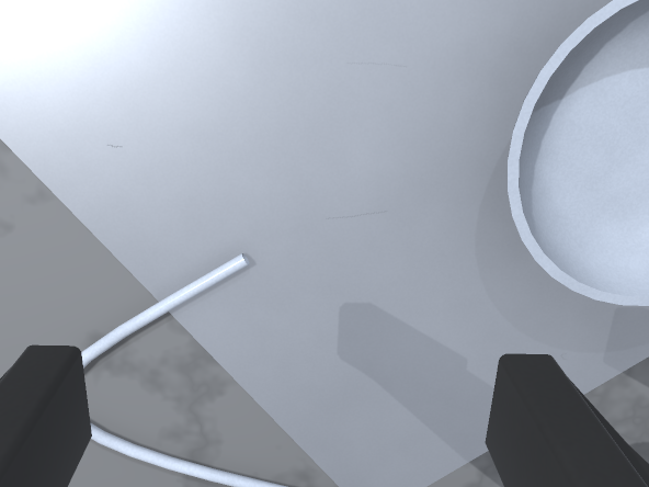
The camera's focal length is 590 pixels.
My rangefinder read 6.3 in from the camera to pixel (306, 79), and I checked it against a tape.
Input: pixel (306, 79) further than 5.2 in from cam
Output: yep
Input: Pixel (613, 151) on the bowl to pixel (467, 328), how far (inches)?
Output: 2.7
